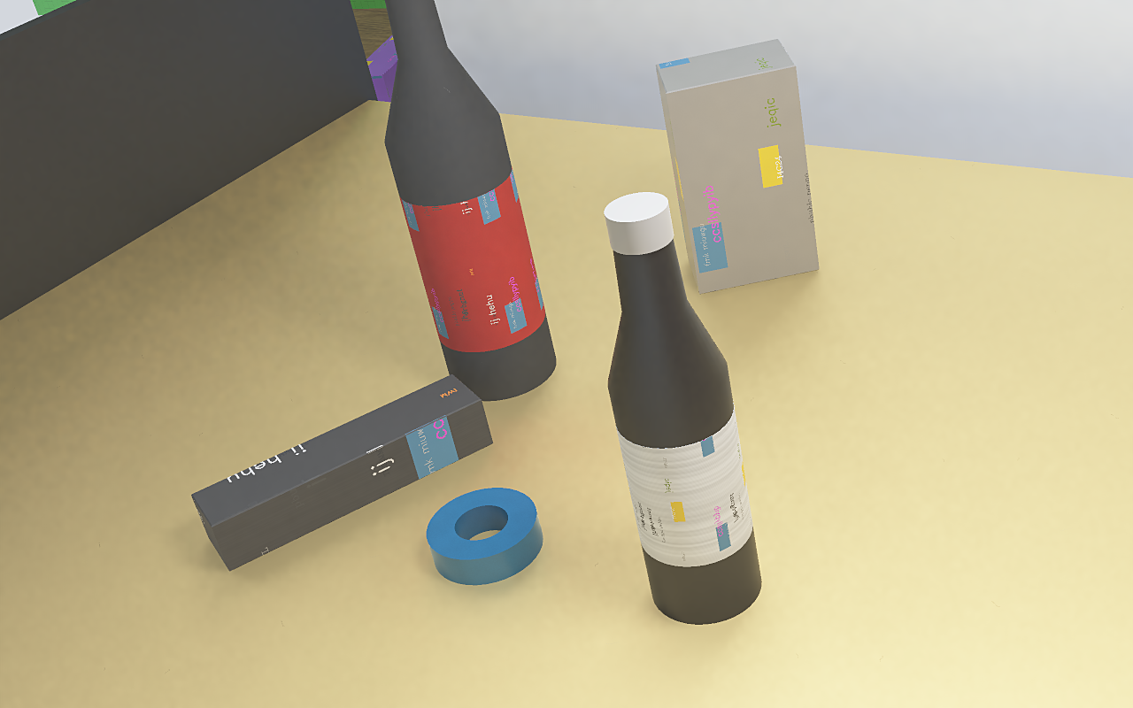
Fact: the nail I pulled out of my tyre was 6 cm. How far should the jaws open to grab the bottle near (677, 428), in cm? Approximately 5.8 centimetres.
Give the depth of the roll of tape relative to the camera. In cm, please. About 80.5 centimetres.
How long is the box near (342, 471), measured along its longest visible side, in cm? Maybe 18.8 centimetres.
